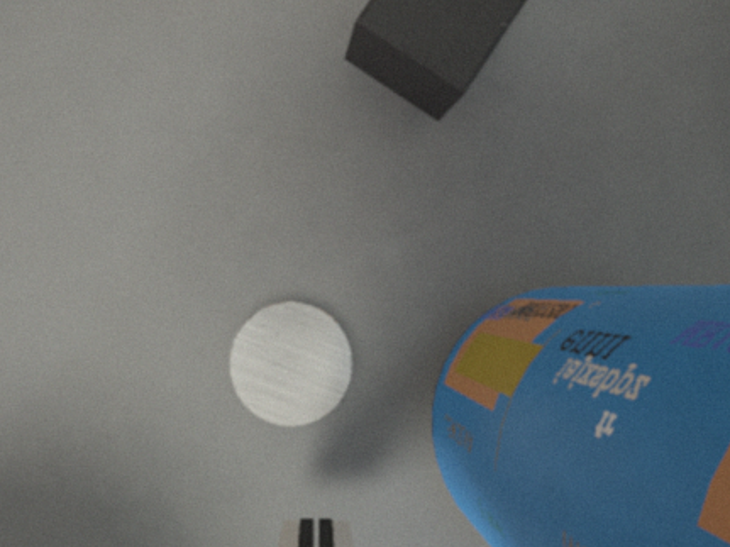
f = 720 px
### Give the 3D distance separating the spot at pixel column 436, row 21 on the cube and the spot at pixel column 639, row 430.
Approx. 0.082 m

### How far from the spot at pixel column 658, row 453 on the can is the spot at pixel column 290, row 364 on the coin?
Approx. 0.086 m

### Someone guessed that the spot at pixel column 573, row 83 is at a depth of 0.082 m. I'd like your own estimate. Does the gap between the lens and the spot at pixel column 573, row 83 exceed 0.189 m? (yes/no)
No

